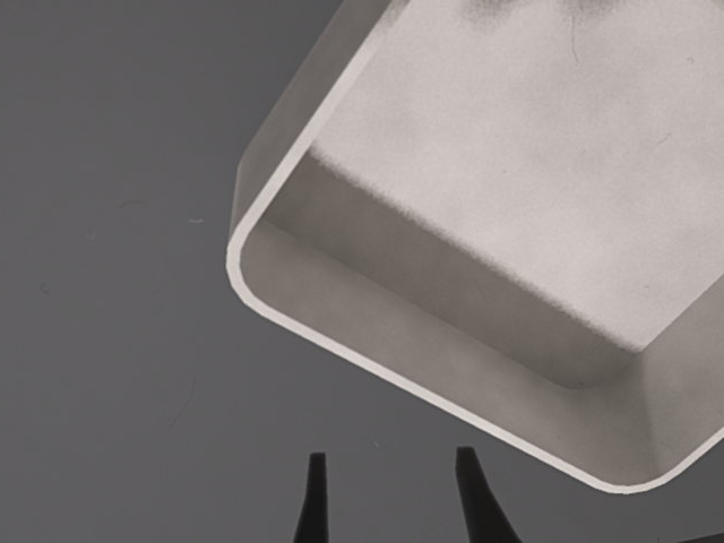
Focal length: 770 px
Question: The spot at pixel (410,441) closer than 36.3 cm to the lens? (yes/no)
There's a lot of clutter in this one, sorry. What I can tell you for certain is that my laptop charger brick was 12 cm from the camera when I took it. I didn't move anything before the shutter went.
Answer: yes

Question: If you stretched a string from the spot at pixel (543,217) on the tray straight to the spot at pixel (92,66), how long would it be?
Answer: 14.2 cm

